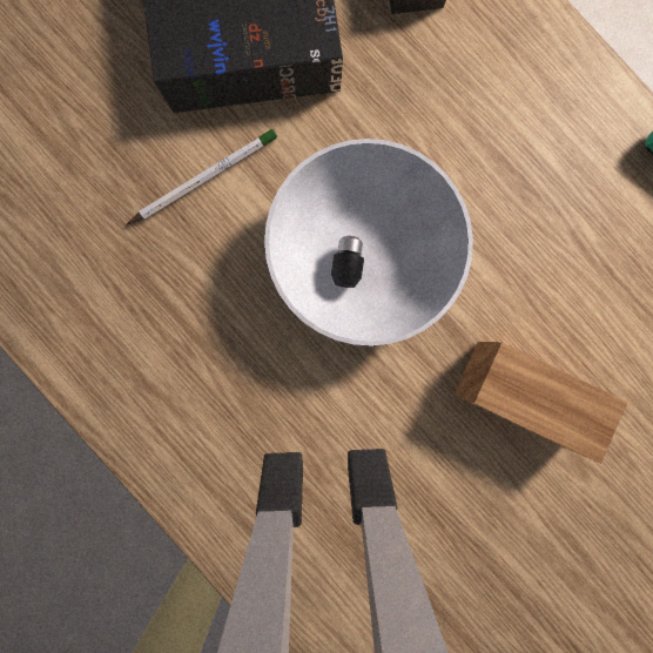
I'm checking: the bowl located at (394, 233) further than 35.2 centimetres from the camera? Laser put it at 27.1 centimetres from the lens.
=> No.
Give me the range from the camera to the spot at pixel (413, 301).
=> 25.8 centimetres.
